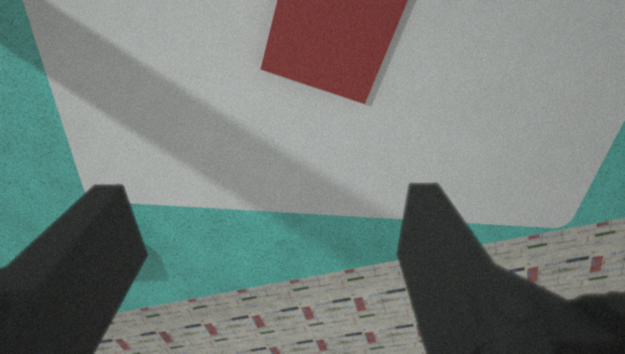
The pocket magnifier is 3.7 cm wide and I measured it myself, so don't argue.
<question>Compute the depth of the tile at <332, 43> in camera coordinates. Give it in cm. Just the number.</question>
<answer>30.5</answer>
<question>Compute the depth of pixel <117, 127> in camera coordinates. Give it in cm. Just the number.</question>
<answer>35.7</answer>
